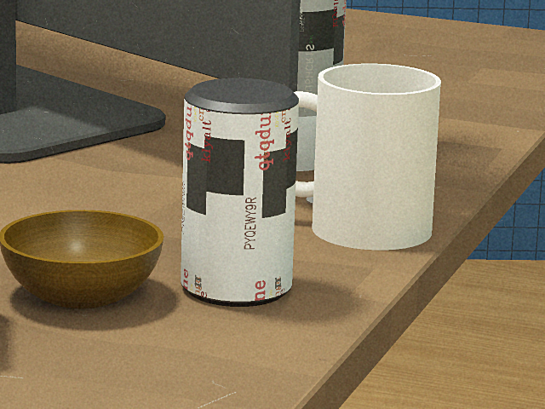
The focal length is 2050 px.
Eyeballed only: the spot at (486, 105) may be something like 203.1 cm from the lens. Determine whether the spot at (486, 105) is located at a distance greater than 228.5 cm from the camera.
Nope
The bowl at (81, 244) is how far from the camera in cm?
122.8 cm
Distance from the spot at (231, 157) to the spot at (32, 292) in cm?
13.8 cm
